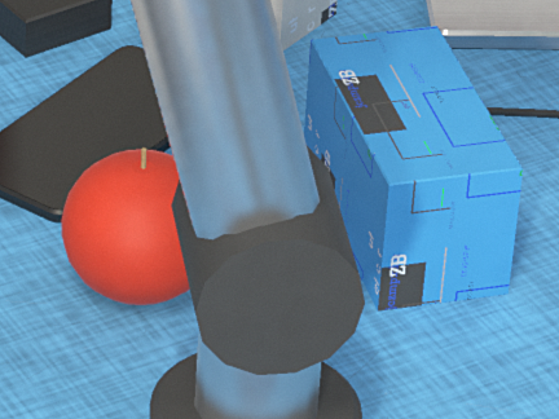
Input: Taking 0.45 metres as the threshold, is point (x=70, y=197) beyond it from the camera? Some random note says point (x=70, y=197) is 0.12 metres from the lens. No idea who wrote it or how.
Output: Yes.
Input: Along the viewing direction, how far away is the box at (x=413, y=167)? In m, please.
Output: 1.58
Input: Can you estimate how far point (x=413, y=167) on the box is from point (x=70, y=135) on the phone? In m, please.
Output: 0.21
